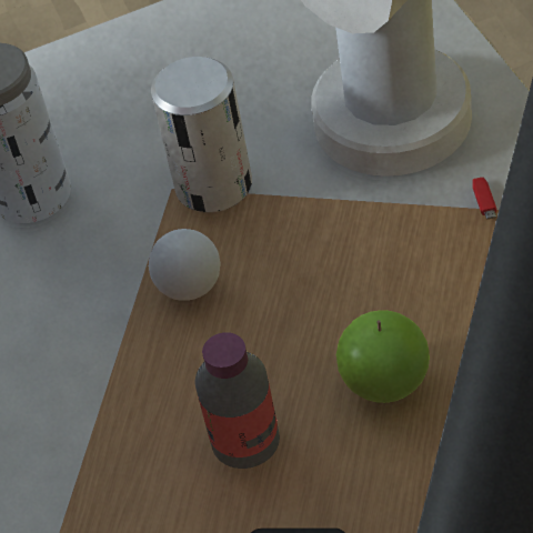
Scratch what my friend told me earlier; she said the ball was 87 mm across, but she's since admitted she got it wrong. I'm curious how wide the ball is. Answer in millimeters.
55 mm
